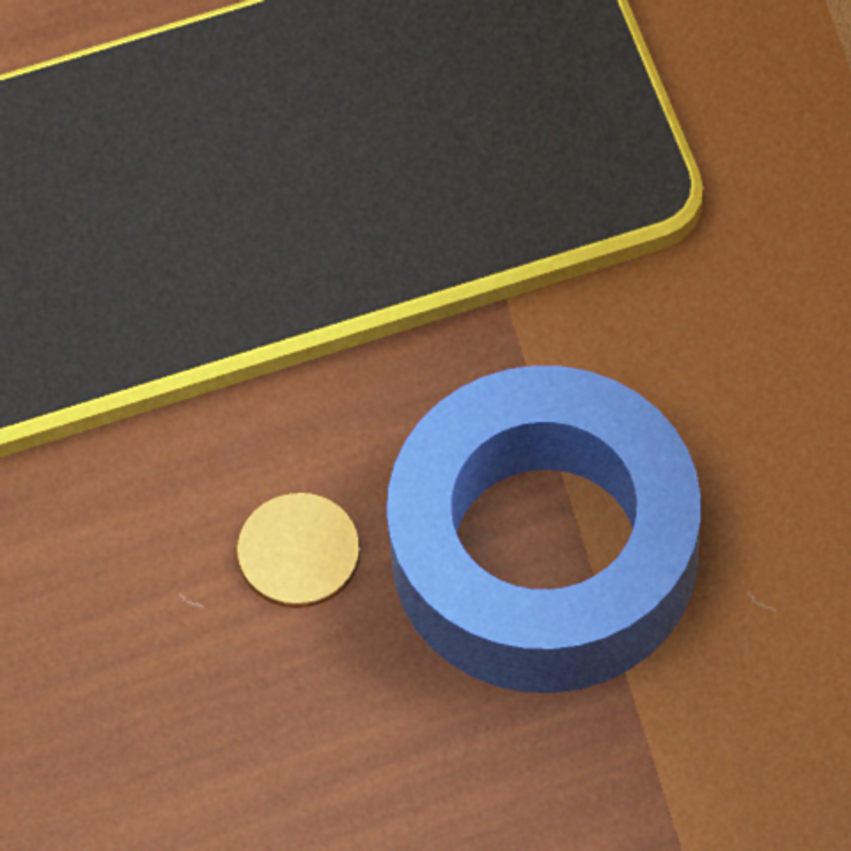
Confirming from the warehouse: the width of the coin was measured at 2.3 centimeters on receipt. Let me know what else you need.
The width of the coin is 2.3 centimeters.
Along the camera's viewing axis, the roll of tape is 91.6 centimeters out.
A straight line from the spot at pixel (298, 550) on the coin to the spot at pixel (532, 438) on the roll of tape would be 5 centimeters long.
